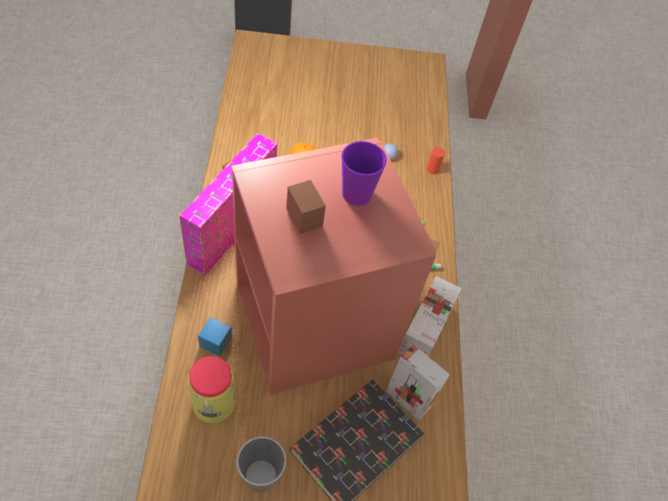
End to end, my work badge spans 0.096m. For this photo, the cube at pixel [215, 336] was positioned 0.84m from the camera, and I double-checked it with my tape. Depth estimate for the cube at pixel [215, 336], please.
0.84m

